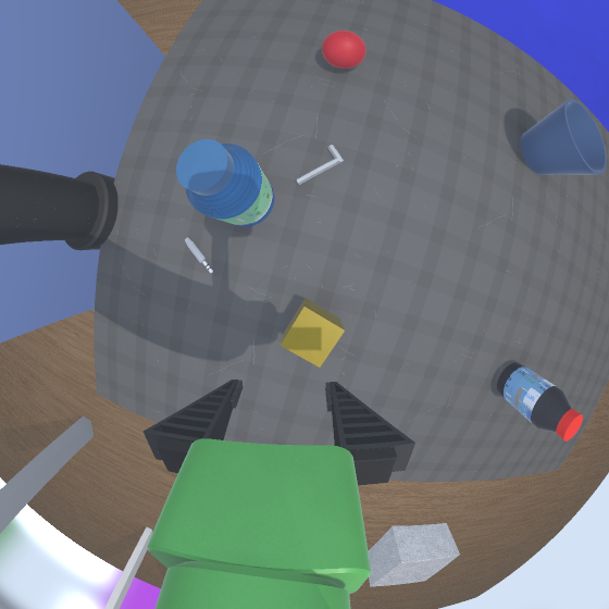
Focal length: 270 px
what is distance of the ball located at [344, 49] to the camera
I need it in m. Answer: approximately 0.161 m
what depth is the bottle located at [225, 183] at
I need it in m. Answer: approximately 0.131 m
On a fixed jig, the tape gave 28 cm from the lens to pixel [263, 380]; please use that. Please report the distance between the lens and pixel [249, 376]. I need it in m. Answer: approximately 0.28 m
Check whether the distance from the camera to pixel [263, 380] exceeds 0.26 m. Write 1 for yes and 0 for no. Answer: 1
